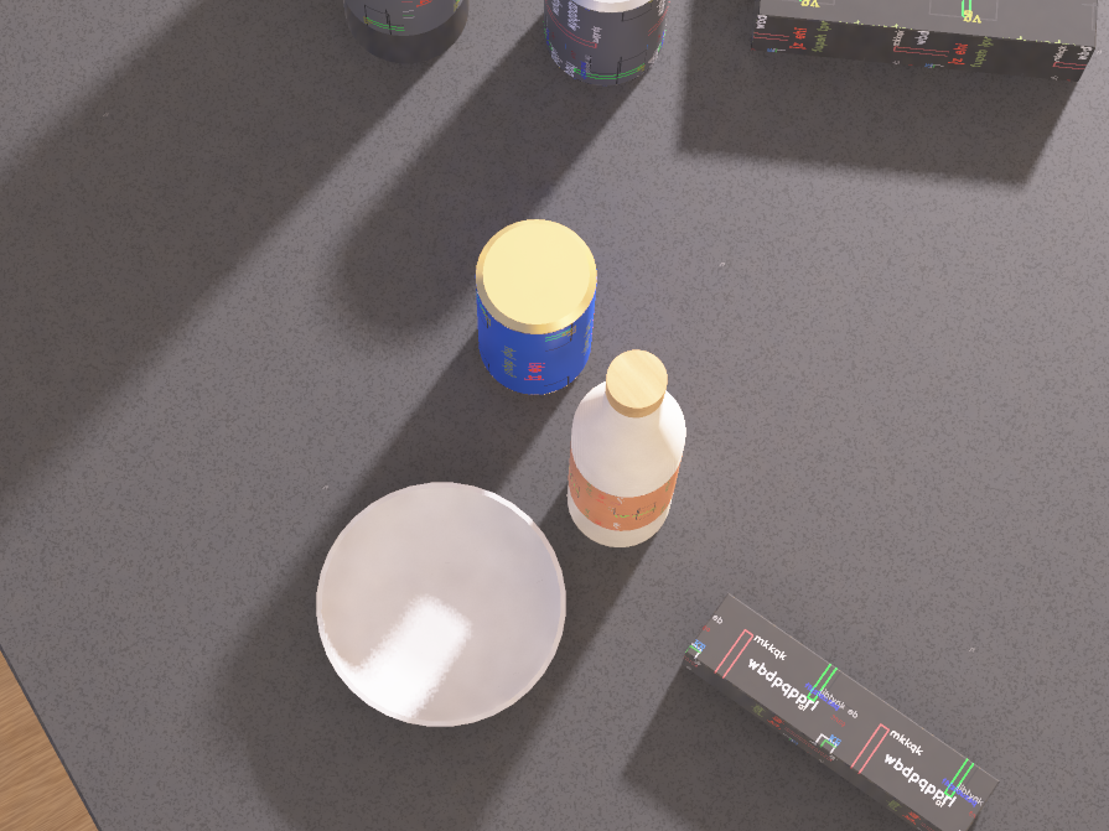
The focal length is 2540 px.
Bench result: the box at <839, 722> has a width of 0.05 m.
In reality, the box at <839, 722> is 0.05 m wide.
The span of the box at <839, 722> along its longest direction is 0.19 m.
